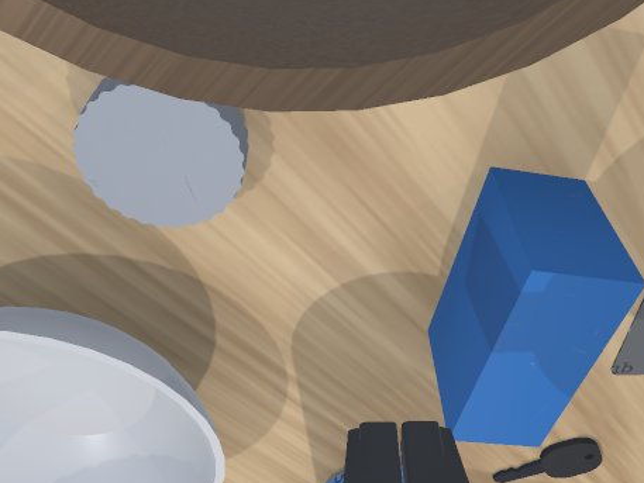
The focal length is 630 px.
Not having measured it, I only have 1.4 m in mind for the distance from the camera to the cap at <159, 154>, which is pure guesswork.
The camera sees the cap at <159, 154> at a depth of 0.16 m.
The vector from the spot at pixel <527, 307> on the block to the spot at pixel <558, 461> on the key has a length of 0.15 m.
